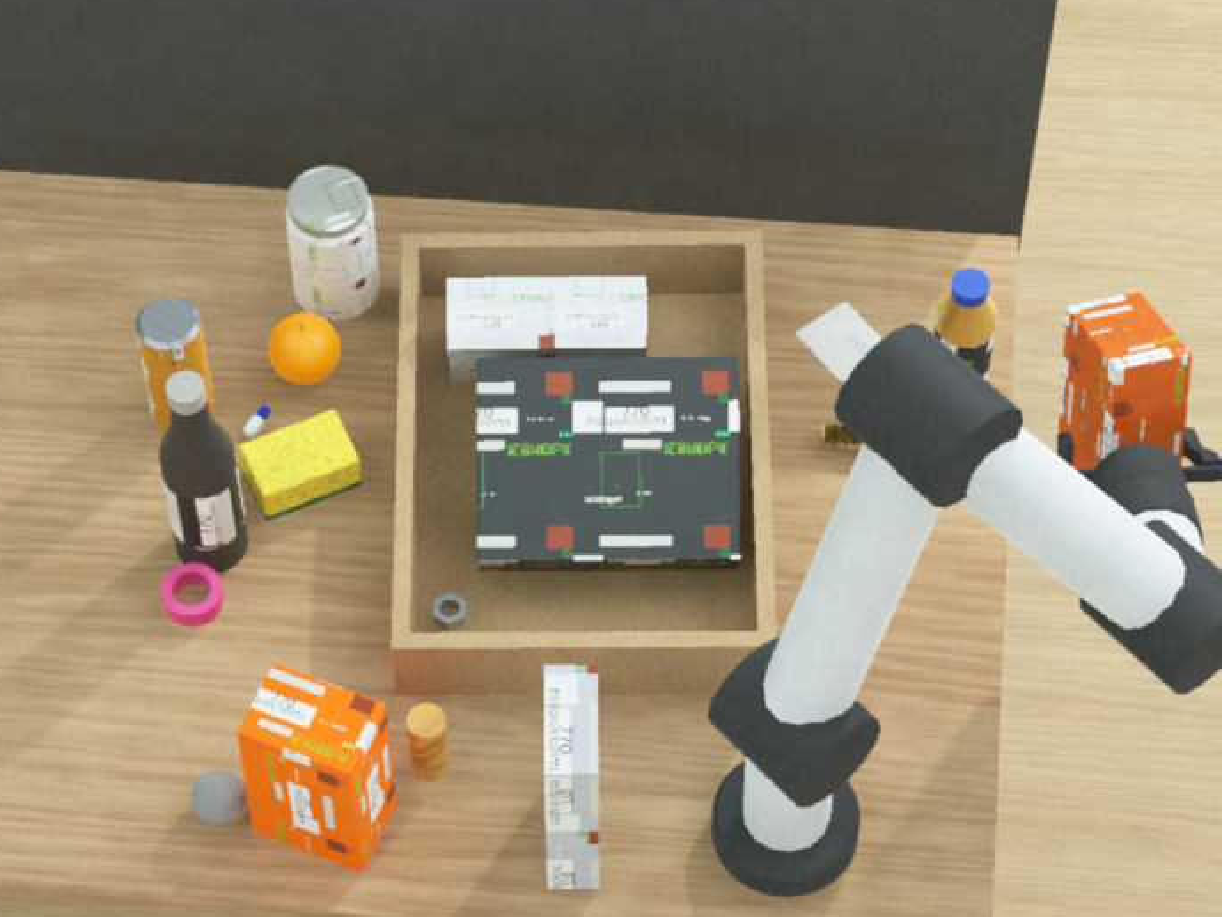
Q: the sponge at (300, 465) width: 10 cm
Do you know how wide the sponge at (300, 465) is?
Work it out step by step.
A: Physical size = 10.0 cm, as given
So the width is 10.0 cm.
